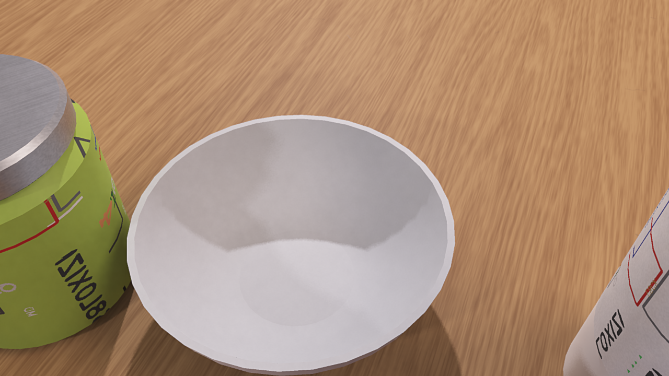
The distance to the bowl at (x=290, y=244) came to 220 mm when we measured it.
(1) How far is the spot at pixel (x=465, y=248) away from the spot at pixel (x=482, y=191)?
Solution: 33 mm
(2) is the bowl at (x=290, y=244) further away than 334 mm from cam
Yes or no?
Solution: no
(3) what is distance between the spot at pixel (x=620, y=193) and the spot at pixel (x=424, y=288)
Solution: 115 mm
